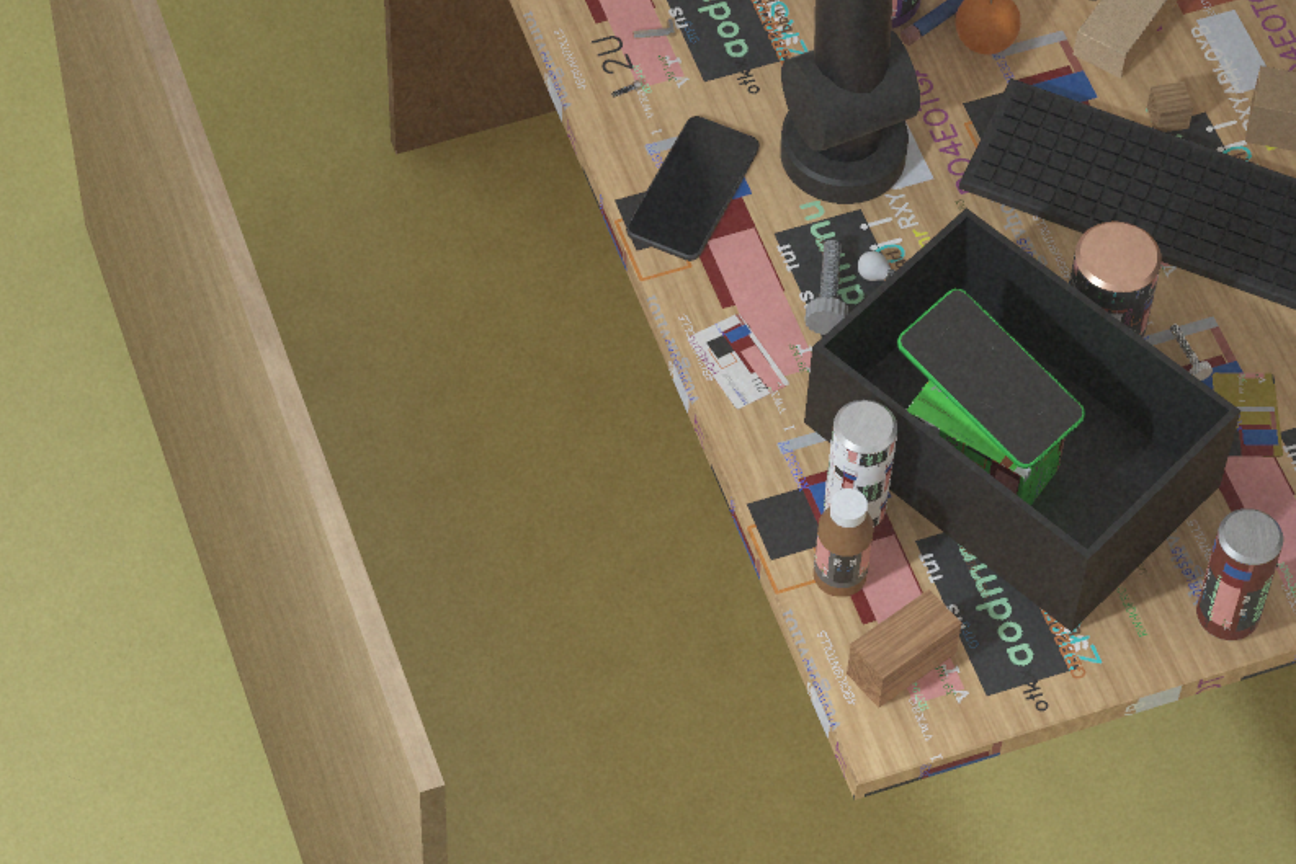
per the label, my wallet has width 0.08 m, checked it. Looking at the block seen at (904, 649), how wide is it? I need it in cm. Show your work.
Depth: about 328.2 cm
Endpoints: (884, 620), (923, 676)
Size in the image = sqrt((923 - 884)^2 + (676 - 620)^2) = 68 px
Focal length: about 3970 px
Real size = depth * size in the image / focal length = 328.2 * 68 / 3970 = 5.6 cm
